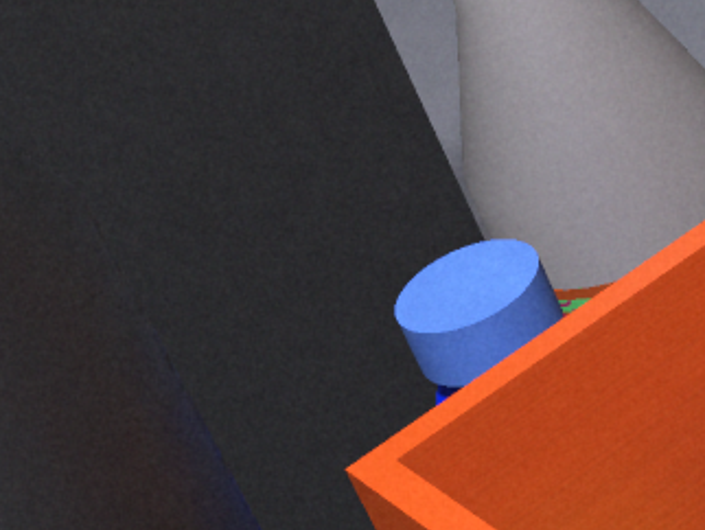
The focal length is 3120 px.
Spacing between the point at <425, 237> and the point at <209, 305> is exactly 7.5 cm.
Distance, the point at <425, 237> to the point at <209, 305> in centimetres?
7.5 cm.
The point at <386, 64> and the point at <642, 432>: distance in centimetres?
35.5 cm.
